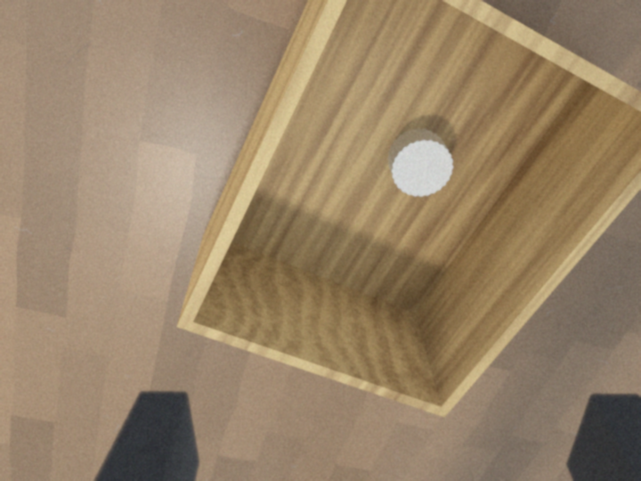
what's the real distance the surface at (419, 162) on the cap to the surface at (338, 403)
203mm
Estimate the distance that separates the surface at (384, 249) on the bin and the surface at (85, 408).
247mm
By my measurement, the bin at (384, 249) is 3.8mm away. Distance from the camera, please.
It looks closer to 341mm, so I'd double-check that 3.8mm.
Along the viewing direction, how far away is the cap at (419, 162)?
294mm
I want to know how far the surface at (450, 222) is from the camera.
333mm
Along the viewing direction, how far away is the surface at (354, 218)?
329mm
